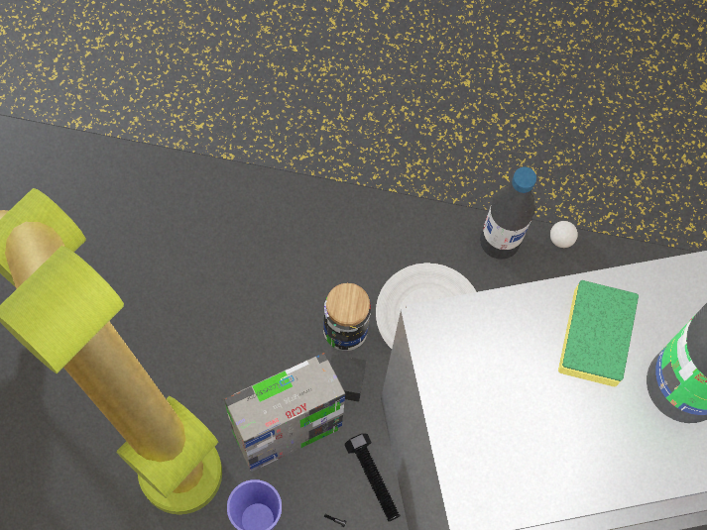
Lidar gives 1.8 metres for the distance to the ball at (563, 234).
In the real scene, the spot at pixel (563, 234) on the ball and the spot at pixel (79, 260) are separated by 0.82 metres, point to point.
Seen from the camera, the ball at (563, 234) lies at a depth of 1.8 metres.
